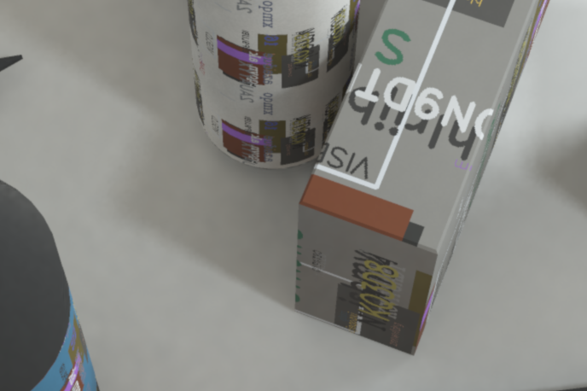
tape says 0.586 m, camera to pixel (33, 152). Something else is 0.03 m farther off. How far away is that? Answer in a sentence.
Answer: That comes to 0.616 m.
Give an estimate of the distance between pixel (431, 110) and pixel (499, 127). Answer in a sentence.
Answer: I get 0.088 m.
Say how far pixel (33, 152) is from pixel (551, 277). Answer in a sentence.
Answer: It comes to 0.18 m.
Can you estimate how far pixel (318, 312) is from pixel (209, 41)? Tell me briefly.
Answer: Straight line: 0.099 m.
